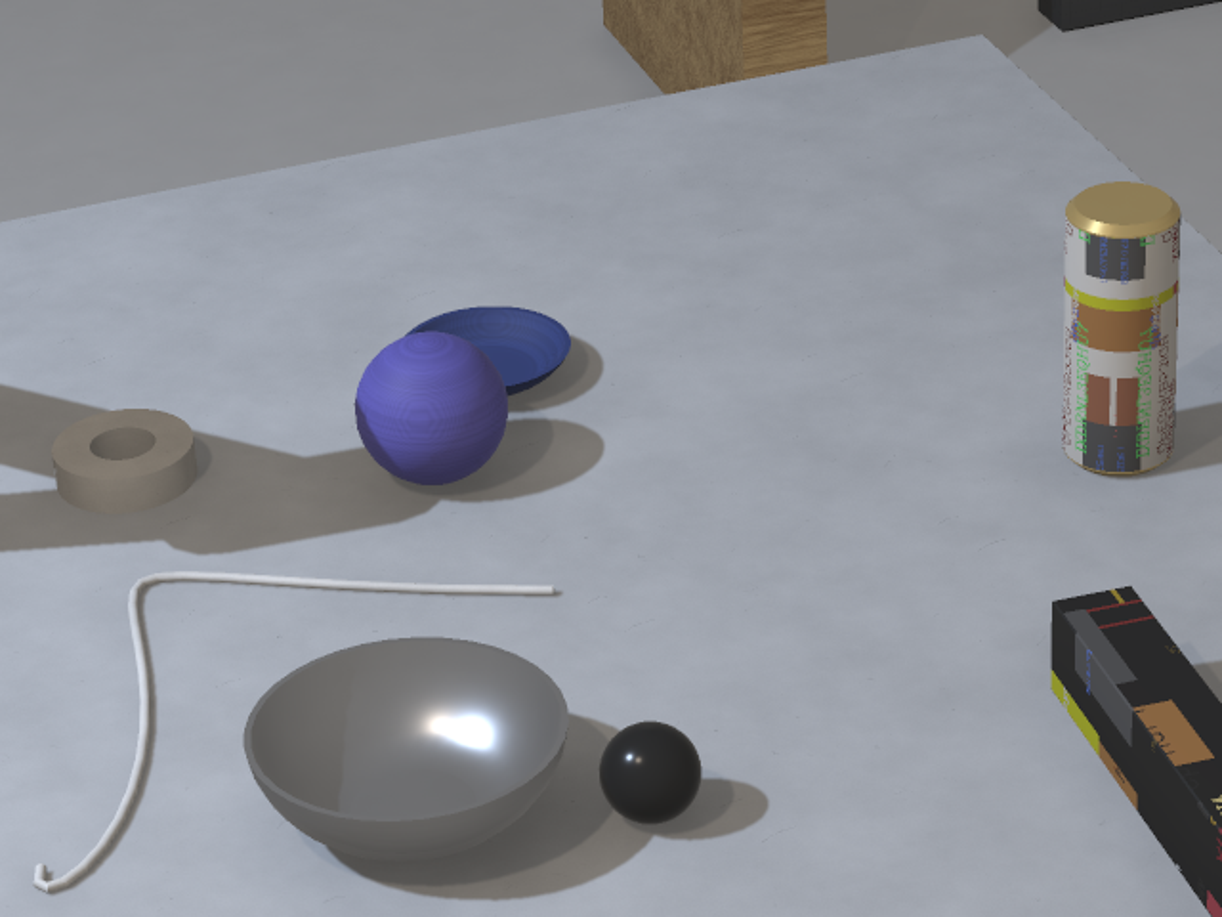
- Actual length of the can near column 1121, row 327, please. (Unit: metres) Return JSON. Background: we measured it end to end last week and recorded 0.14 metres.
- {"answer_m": 0.14}
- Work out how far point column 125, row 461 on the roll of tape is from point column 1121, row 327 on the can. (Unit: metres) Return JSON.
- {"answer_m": 0.48}
